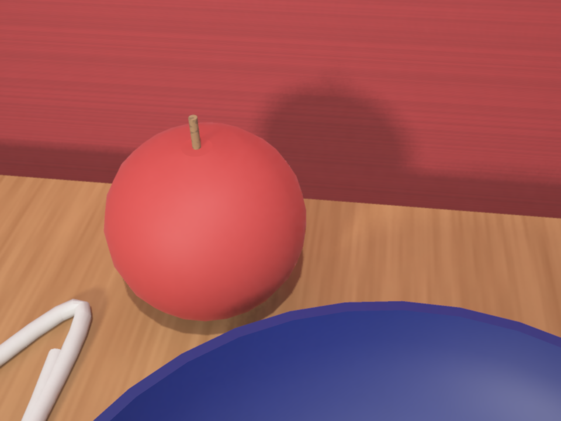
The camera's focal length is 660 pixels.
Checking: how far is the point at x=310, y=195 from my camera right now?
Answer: 332 mm
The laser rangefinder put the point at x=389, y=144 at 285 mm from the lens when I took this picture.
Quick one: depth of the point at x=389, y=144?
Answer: 285 mm
